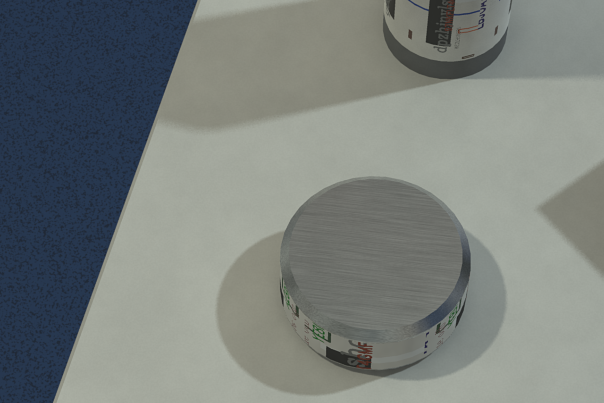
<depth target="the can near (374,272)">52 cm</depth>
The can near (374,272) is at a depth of 52 cm.
